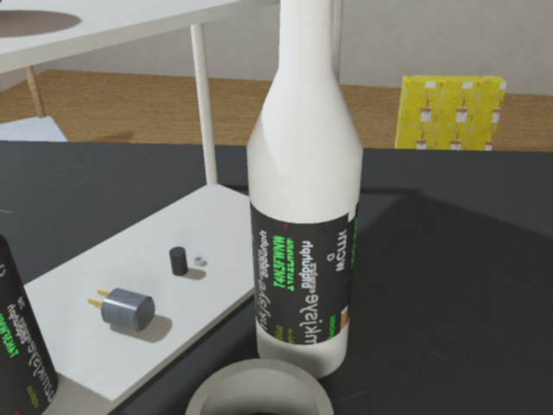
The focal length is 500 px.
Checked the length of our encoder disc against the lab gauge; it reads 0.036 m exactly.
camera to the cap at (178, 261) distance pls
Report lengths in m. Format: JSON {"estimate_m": 0.48}
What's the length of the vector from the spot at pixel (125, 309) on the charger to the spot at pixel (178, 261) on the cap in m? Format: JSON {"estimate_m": 0.079}
